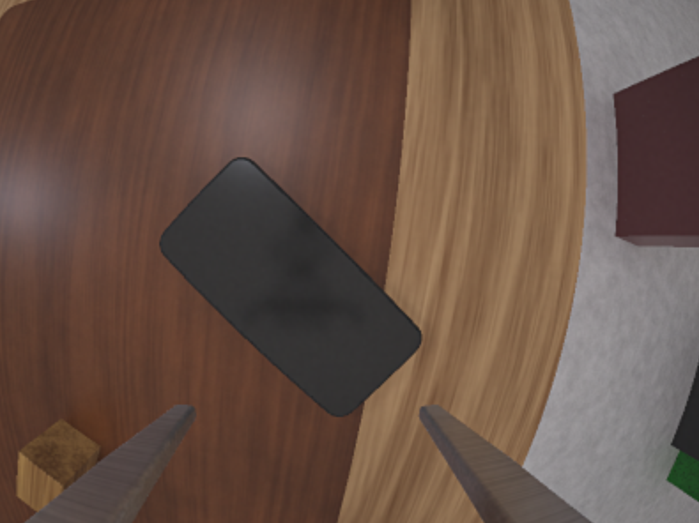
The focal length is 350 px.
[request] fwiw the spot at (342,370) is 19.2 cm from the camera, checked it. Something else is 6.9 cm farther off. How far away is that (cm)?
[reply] 26.1 cm
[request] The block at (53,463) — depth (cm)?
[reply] approx. 13.4 cm
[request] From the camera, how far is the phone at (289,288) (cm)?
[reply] approx. 18.6 cm
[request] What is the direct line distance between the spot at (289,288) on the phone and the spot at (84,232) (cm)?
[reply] approx. 13.9 cm
